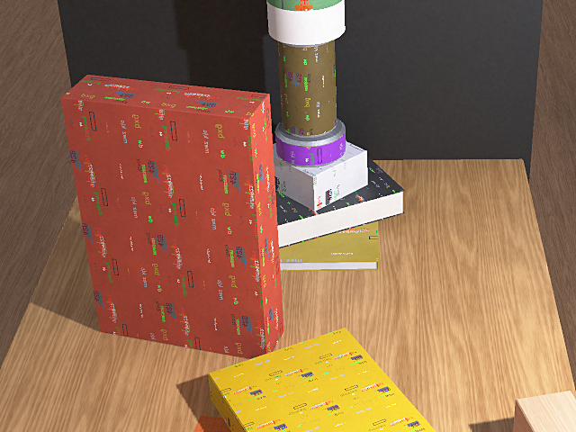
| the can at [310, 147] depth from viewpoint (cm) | 131.6 |
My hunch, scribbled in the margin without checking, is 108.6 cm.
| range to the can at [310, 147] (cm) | 131.6 |
